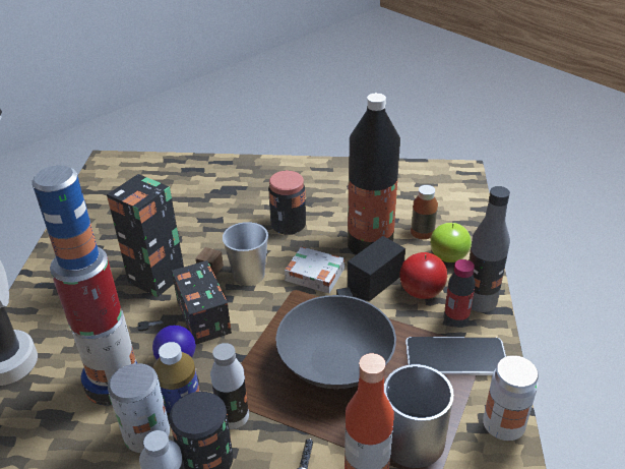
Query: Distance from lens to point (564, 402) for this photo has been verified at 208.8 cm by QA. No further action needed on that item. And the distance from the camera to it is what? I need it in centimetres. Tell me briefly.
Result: That's 208.8 cm.
